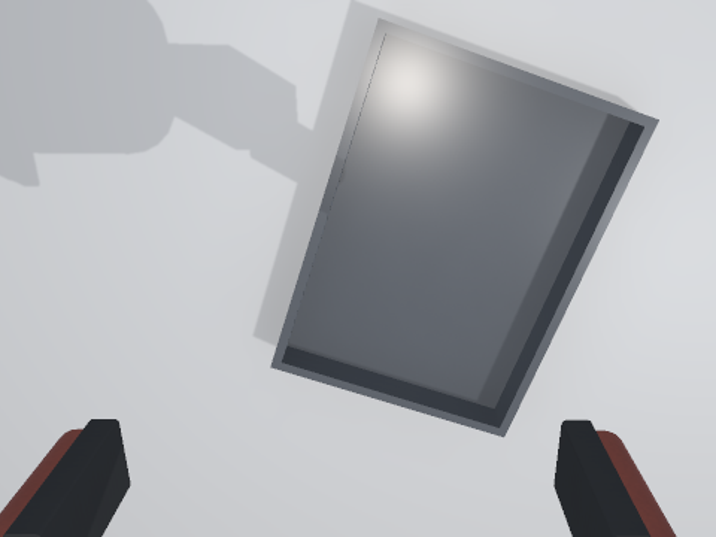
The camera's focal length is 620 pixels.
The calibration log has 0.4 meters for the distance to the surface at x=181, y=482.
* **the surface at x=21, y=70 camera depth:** 0.314 meters
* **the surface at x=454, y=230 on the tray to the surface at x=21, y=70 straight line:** 0.232 meters
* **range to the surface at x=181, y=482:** 0.4 meters
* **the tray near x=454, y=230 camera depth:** 0.326 meters
